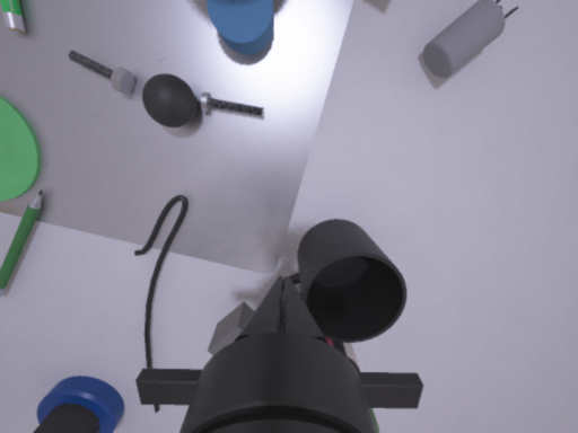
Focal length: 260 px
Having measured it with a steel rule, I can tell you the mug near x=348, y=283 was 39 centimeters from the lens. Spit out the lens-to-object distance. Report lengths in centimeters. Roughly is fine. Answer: 39
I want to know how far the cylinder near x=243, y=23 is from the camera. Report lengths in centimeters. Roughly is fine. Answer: 26
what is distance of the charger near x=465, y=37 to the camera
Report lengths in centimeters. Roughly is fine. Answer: 27
